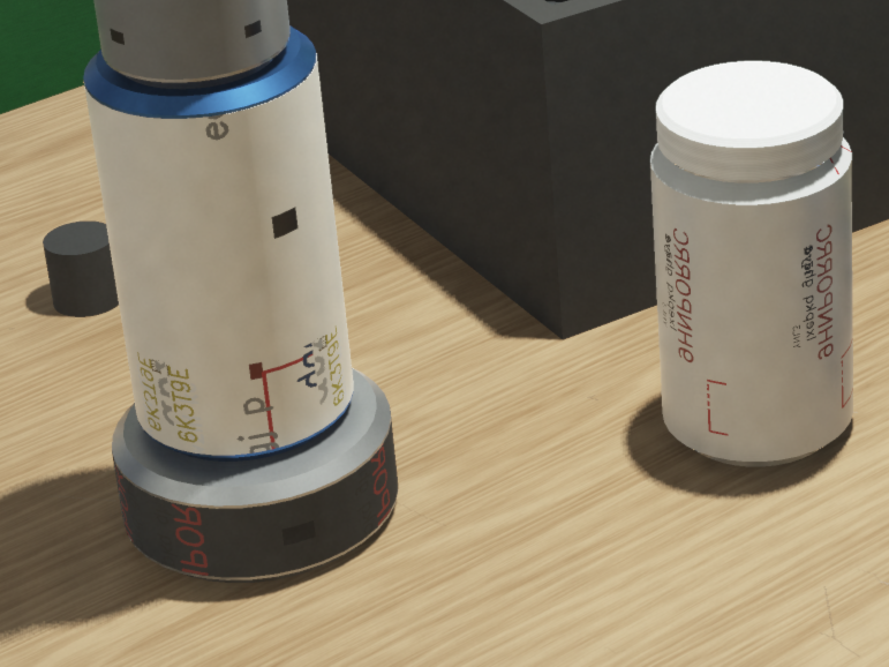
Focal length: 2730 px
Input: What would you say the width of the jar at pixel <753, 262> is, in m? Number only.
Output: 0.061
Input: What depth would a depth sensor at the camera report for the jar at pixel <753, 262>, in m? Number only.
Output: 0.831
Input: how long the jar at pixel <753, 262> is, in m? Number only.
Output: 0.128
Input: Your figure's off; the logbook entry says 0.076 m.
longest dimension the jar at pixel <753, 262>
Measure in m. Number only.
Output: 0.076
